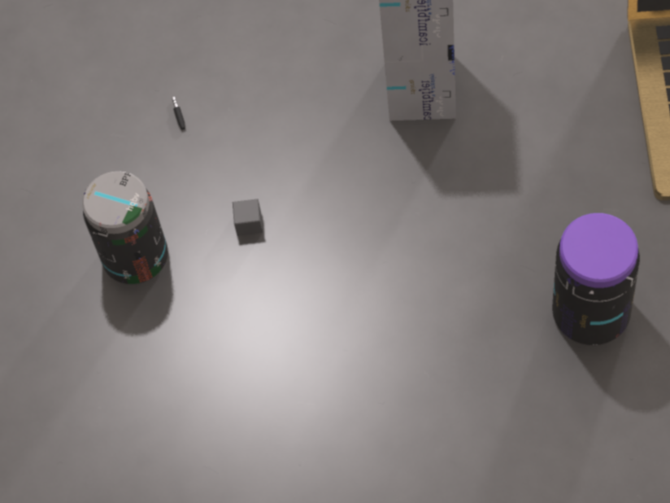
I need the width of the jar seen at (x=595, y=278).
Approximately 0.2 ft

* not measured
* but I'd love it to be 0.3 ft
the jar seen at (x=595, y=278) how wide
Approximately 0.2 ft

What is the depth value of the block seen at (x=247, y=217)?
Approximately 5.6 ft

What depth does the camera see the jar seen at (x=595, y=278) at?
Approximately 5.1 ft

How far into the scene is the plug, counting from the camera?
Approximately 5.8 ft

